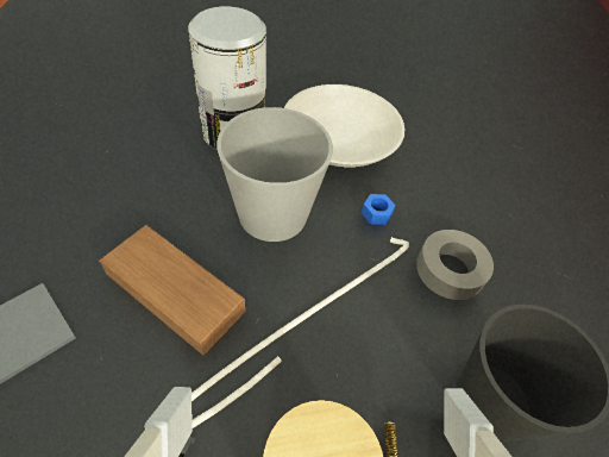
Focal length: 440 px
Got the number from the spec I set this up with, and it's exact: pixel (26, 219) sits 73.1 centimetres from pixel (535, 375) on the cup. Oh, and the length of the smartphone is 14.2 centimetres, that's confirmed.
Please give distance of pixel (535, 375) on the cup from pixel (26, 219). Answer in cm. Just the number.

73.1

